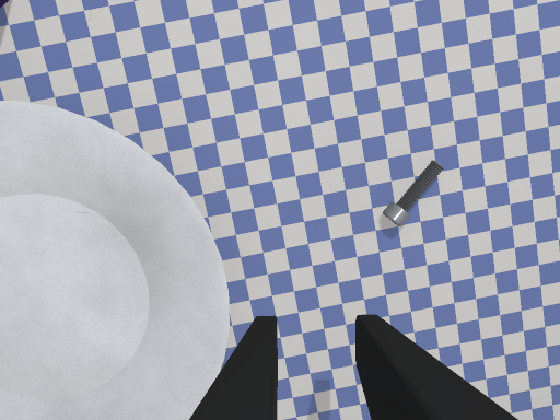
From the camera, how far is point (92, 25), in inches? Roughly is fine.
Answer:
6 inches.
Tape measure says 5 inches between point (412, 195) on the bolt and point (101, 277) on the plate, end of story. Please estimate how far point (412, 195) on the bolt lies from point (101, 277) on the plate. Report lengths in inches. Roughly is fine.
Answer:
5 inches.
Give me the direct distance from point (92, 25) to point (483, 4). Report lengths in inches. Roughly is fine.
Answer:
6 inches.
